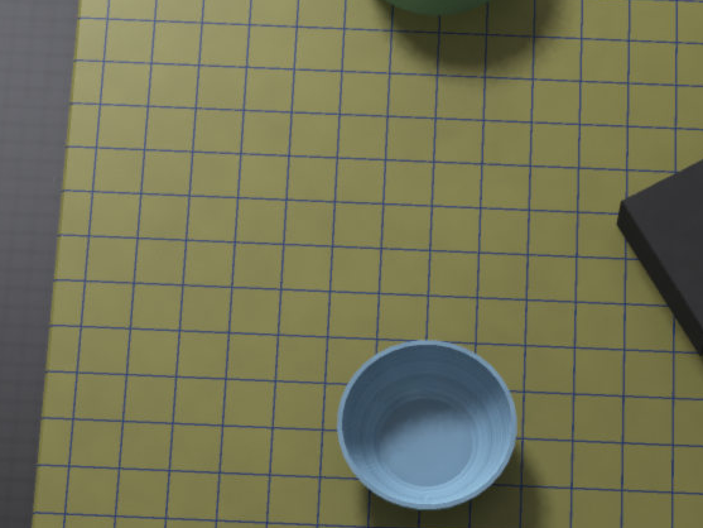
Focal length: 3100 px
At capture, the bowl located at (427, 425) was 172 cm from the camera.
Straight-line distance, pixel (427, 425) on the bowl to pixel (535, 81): 22 cm.
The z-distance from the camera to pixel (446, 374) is 172 cm.
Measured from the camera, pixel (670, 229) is 173 cm away.
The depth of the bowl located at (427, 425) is 172 cm.
